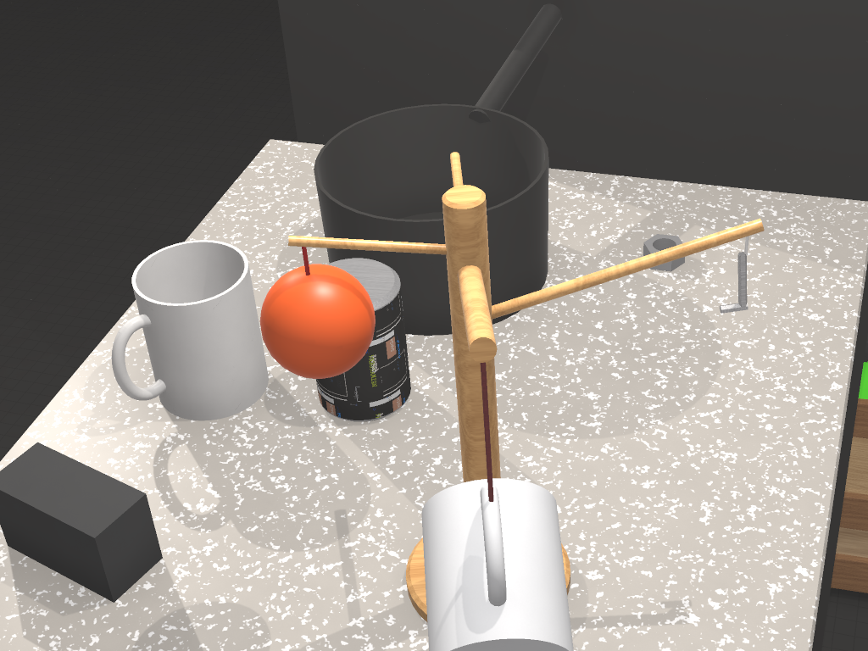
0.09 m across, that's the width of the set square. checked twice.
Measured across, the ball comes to 0.07 m.
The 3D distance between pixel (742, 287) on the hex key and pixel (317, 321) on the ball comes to 0.25 m.
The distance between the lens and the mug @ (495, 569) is 0.74 m.
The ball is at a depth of 0.77 m.
